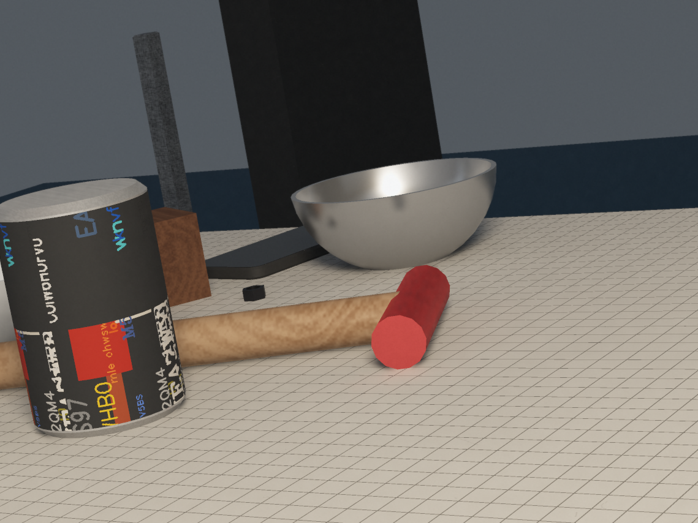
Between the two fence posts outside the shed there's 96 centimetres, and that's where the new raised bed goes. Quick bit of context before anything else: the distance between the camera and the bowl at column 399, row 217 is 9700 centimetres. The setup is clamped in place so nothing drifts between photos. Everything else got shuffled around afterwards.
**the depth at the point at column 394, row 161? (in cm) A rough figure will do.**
364 centimetres

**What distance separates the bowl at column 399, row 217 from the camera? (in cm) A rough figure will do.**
Roughly 104 centimetres. The 9700 centimetres figure must have the wrong number or unit.

